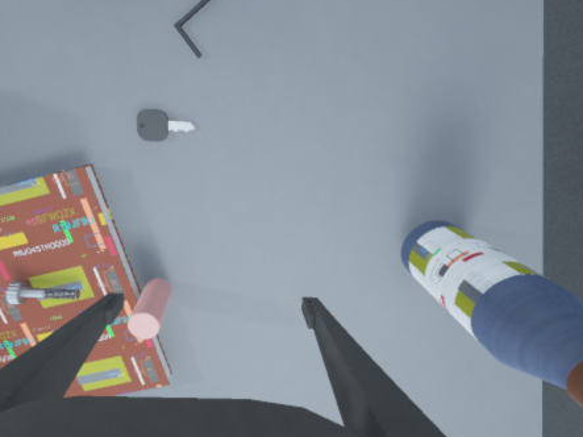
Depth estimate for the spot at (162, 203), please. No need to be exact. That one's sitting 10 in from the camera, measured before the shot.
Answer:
Based on your figure, 10 in.
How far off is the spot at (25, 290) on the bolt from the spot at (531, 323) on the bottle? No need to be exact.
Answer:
13 in
